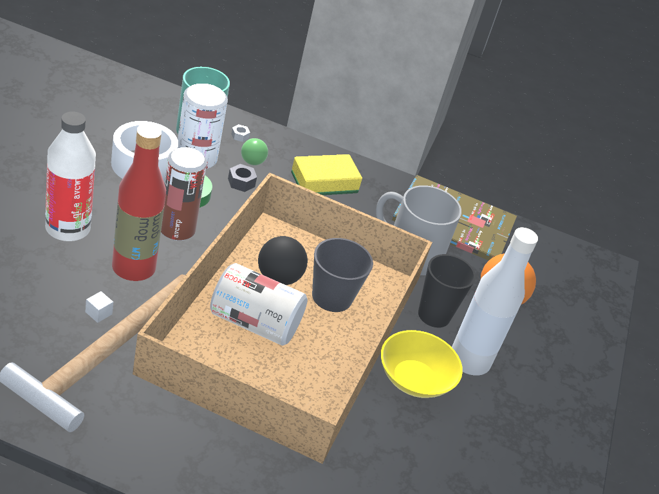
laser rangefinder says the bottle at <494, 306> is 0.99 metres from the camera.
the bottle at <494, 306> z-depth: 0.99 metres.
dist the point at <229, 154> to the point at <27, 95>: 0.26 metres.
